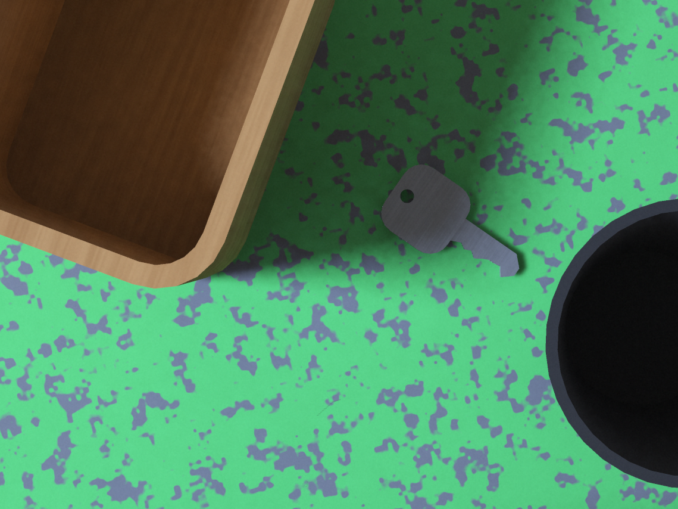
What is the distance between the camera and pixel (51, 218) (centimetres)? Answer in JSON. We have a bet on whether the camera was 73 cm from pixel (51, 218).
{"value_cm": 48.2}
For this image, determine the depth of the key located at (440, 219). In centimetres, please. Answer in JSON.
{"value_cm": 51.5}
